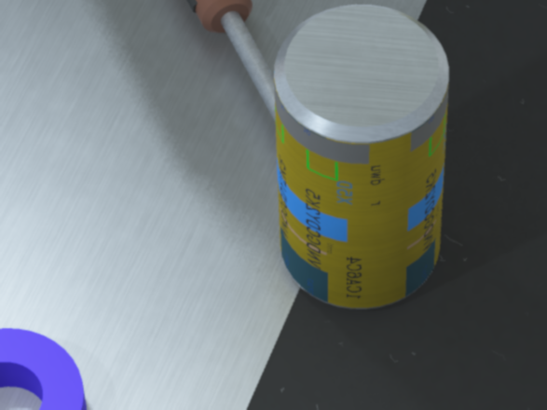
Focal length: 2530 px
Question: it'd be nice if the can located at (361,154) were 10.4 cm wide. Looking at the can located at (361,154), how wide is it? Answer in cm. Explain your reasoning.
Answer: Depth ≈ 97.6 cm
Edges: (277, 157), (444, 157)
Size in pixels = 444 − 277 = 167 px
True size = depth × size in pixels ÷ focal length = 97.6 × 167 ÷ 2530 = 6.4 cm
